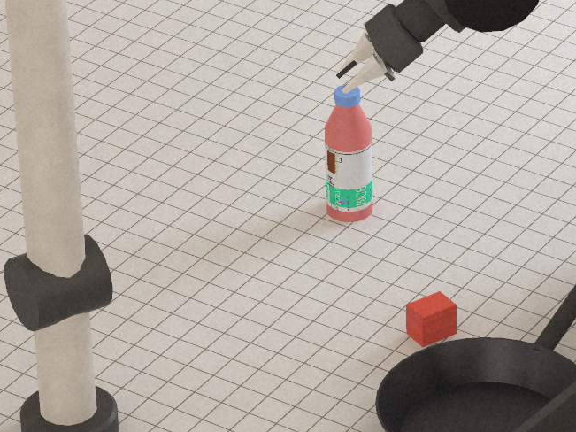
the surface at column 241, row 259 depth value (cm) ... 384
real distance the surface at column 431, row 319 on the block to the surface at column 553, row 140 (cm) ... 46
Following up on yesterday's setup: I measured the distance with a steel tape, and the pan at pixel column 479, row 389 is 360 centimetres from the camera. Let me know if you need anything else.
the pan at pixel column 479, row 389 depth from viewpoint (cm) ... 360
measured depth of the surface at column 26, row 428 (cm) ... 352
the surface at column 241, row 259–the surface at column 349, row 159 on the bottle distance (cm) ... 17
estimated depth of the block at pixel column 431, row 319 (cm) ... 366
